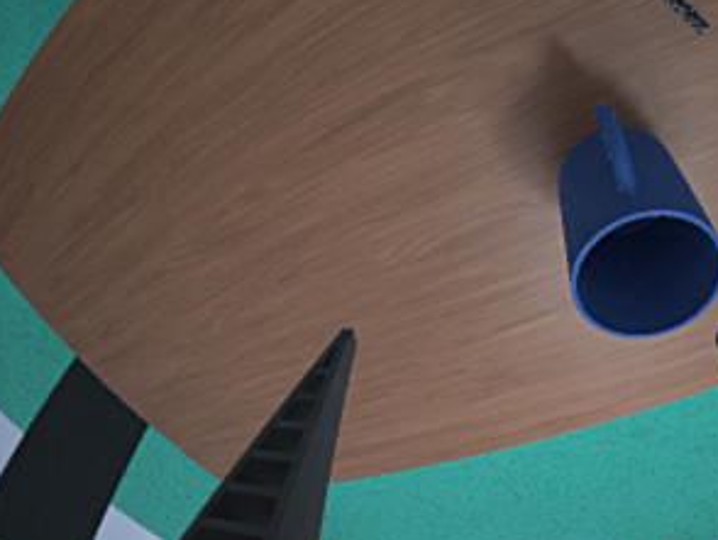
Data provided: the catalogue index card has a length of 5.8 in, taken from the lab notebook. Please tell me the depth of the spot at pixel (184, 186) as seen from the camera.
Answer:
Estimated at 16.7 in.
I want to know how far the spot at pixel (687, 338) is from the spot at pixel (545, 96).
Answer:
approx 10.2 in
